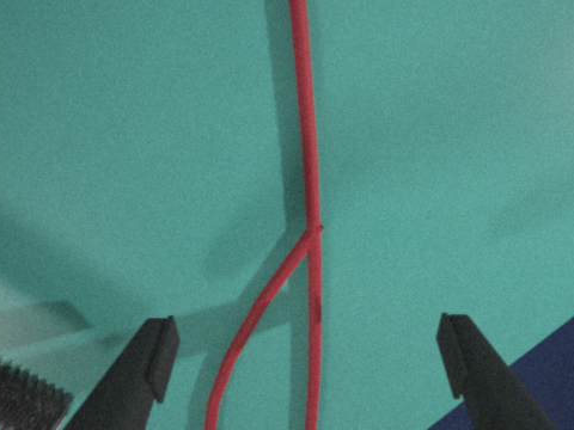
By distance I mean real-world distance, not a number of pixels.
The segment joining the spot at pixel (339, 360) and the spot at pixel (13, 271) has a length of 0.101m.
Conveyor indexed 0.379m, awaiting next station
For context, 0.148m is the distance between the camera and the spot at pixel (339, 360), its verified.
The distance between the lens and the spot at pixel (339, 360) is 0.148m.
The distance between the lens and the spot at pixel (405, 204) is 0.128m.
